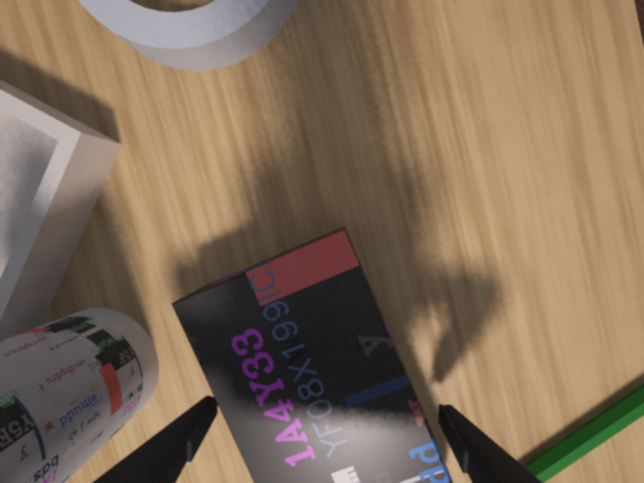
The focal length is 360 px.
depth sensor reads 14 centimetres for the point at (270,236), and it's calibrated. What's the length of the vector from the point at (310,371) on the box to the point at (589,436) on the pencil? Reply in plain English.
Straight line: 10.8 centimetres.
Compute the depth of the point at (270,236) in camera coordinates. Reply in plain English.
The stated value is 14 centimetres.
